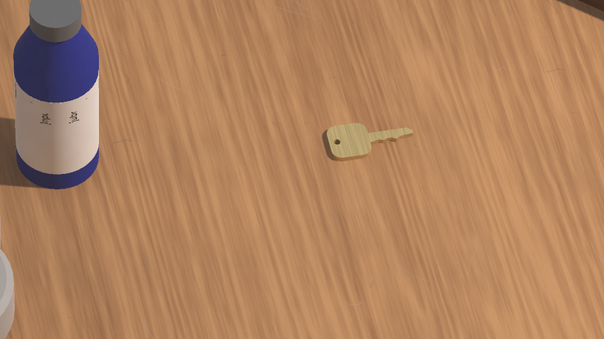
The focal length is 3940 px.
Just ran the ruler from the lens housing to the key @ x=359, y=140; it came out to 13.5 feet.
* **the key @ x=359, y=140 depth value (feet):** 13.5
